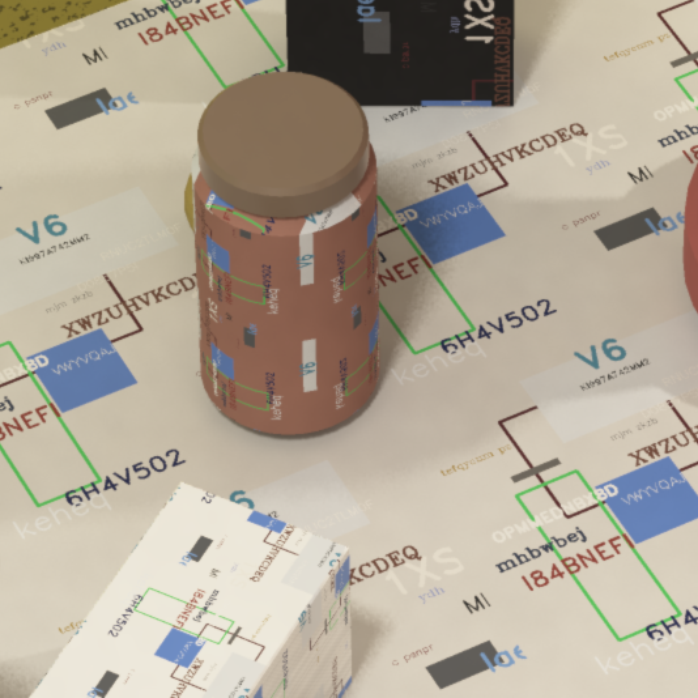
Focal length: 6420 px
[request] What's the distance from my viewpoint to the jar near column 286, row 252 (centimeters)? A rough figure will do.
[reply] around 229 cm
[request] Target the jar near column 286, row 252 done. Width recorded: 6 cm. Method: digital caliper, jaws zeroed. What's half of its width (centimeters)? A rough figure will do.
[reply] 3 cm
